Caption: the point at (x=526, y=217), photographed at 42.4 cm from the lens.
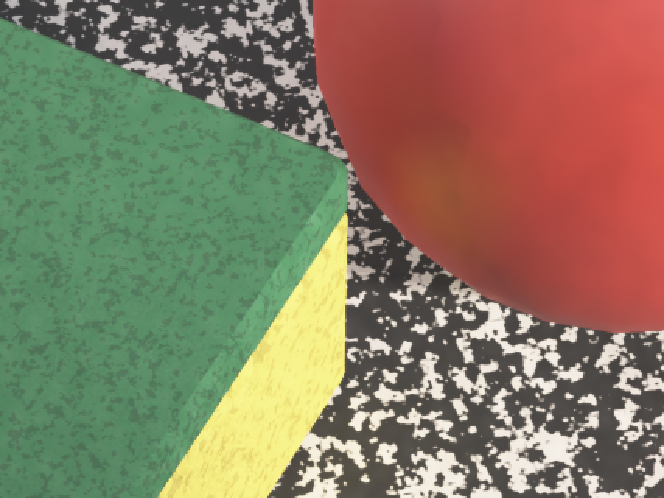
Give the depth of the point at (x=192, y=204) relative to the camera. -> 42.4 cm
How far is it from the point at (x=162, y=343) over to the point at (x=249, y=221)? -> 2.1 cm
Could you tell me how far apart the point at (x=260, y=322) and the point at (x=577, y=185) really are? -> 4.2 cm
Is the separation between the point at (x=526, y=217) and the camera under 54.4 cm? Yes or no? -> yes
